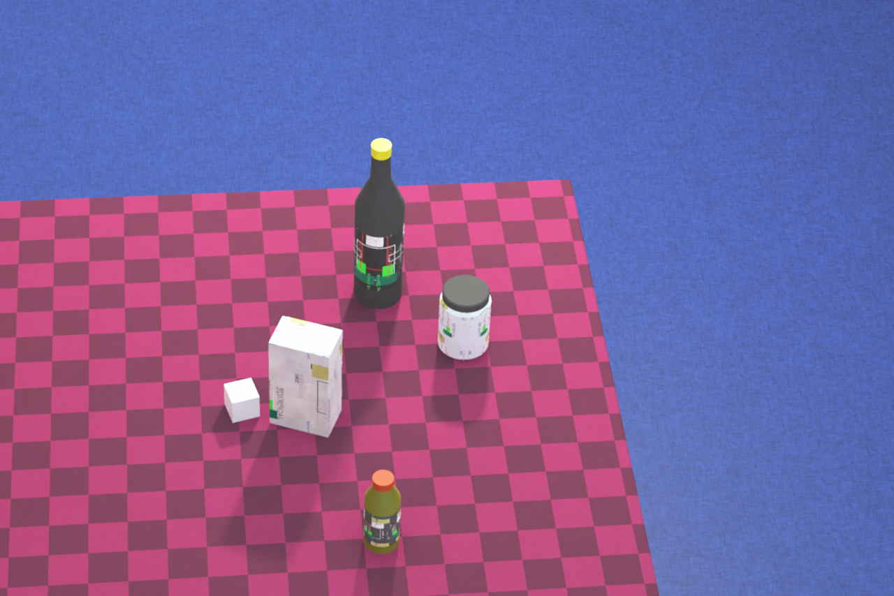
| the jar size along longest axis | 0.13 meters |
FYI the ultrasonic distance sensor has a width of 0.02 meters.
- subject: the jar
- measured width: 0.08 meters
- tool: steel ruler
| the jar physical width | 0.08 meters |
